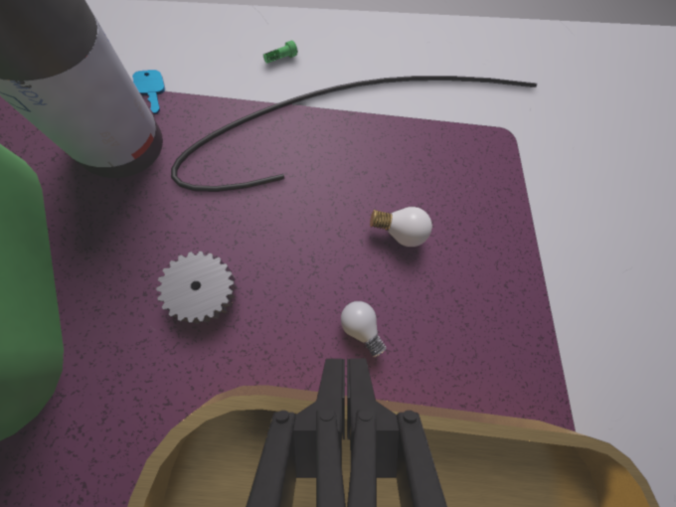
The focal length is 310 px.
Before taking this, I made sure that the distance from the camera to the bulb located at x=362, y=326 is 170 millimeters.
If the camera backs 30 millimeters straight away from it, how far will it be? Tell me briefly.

That comes to 200 millimeters.

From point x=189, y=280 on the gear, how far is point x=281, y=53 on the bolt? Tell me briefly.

Straight line: 174 millimeters.

